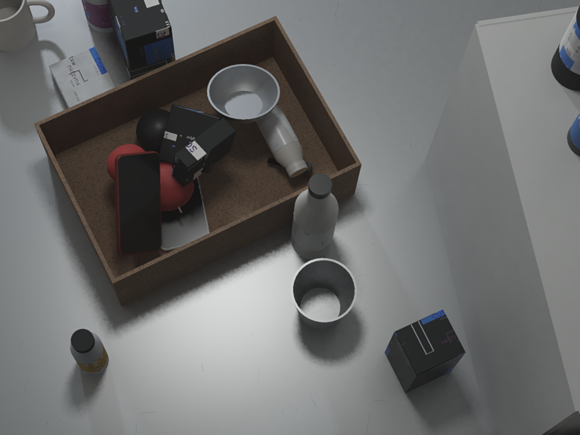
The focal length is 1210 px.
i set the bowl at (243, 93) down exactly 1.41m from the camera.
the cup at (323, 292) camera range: 1.4m.
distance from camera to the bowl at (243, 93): 1.41m.
